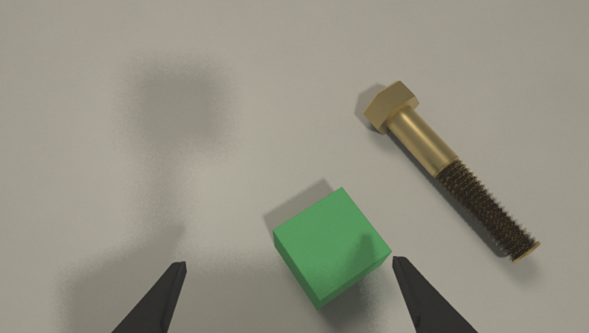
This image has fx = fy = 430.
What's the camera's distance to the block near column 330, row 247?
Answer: Around 18.1cm.
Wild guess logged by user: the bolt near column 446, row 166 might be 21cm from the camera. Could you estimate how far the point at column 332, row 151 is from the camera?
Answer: Depth: 23cm.
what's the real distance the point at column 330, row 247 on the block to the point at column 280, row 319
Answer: It's about 4.2cm.
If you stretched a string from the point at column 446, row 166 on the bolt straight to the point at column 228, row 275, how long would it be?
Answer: I'd say 11.5cm.
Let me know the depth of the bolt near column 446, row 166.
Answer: Looks like 20.6cm.
